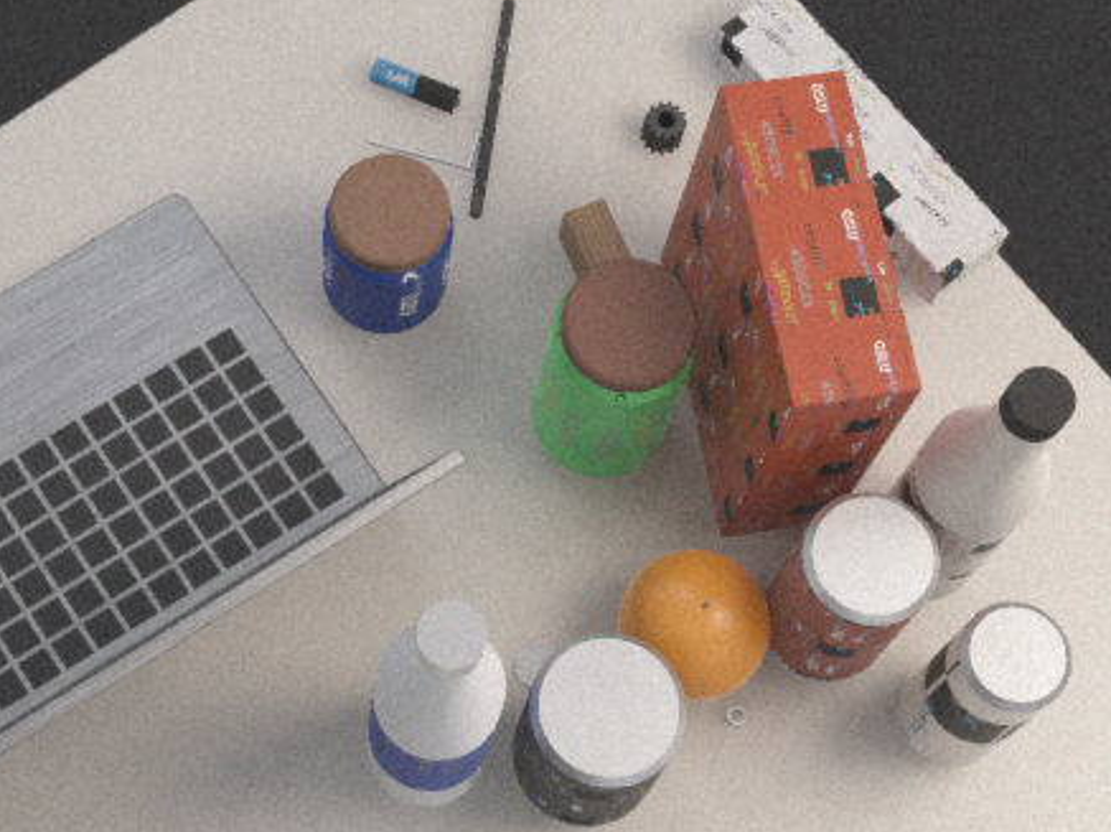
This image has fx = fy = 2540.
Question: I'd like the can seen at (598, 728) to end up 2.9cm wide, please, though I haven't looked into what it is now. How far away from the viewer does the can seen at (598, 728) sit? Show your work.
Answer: Actual size: about 7.2 cm
Edges: (526, 701), (670, 759)
Size in pixels = sqrt((670 - 526)^2 + (759 - 701)^2) = 155 px
Distance = focal length * actual size / size in pixels = 2540 * 7.2 / 155 = 118.0 cm
